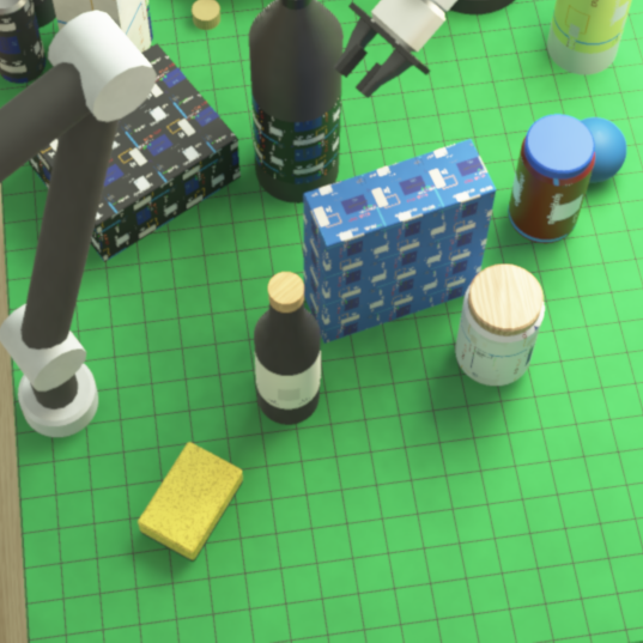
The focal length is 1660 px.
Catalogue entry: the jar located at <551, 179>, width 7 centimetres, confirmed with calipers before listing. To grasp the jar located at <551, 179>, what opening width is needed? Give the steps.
True span = 7.0 cm (as stated)
No estimate is needed, so the answer is 7.0 cm.
